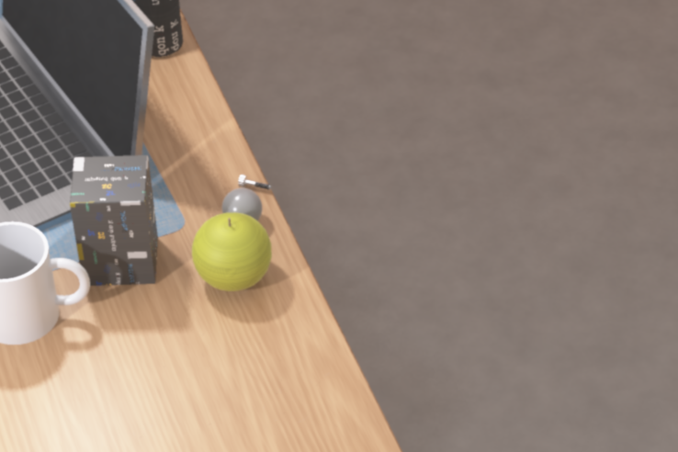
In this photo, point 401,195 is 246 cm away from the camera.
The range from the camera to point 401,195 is 246 cm.
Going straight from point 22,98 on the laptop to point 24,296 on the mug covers 26 cm.
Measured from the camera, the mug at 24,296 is 142 cm away.
